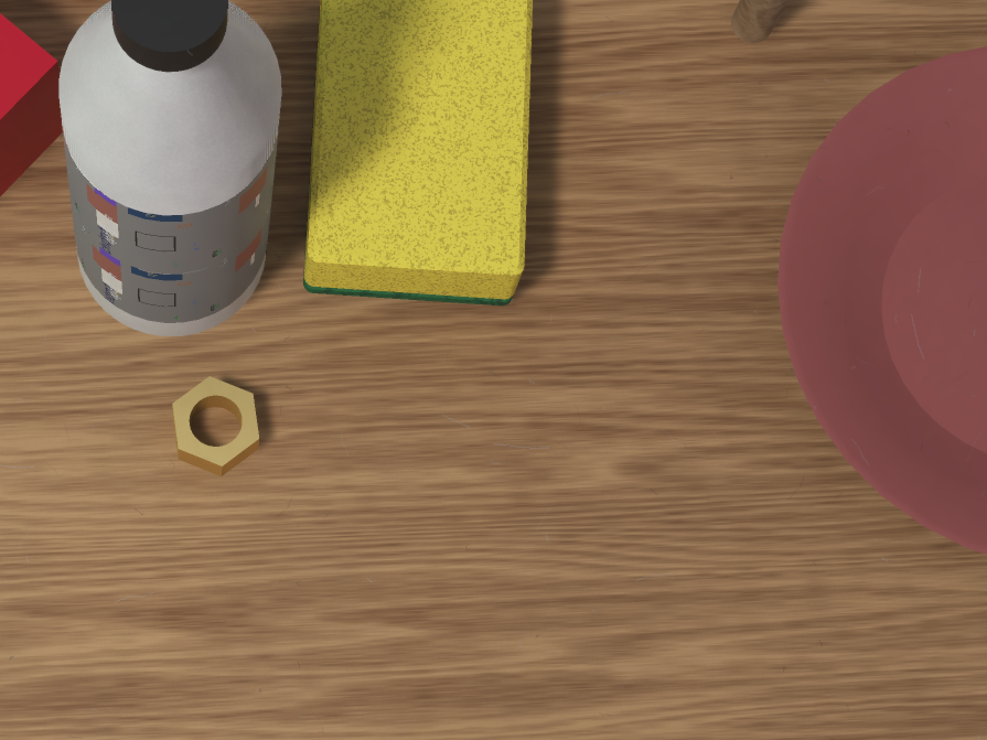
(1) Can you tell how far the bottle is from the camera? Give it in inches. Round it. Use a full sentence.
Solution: The z-distance from the camera to the bottle is 28 in.
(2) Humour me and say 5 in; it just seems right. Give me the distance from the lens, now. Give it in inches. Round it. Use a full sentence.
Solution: In camera coordinates, the bottle has a depth of 28 in.
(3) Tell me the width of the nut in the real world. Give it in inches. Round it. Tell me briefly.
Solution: For the nut, the width is 1 in.
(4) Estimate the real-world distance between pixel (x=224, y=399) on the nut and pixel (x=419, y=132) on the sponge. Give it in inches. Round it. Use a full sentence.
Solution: A straight line from pixel (x=224, y=399) on the nut to pixel (x=419, y=132) on the sponge would be 4 in long.
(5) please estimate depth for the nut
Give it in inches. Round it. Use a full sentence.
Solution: The camera sees the nut at a depth of 33 in.
